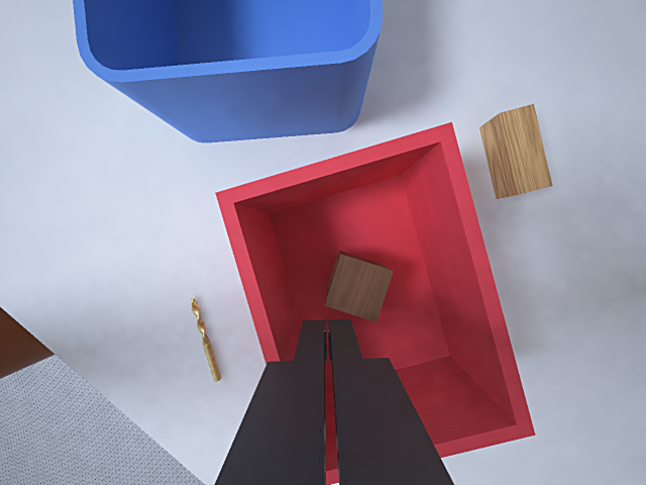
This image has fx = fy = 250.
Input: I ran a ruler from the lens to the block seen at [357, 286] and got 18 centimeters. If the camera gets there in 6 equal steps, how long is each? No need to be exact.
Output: 3 centimeters
